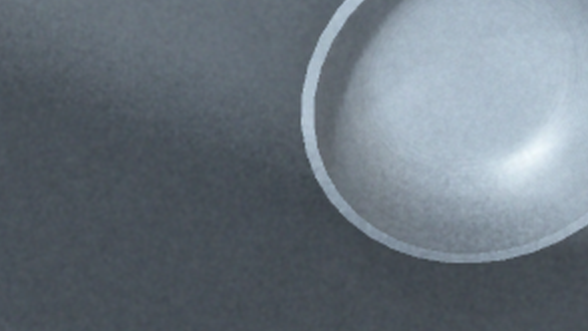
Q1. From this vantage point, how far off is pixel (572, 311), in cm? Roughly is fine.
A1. 25

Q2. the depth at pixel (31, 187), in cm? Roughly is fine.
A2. 23

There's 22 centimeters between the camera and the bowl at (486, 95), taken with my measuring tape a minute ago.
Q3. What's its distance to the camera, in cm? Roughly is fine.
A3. 22

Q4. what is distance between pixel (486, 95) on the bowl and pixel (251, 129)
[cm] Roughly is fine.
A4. 7

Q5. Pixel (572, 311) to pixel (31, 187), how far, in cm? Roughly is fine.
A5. 18

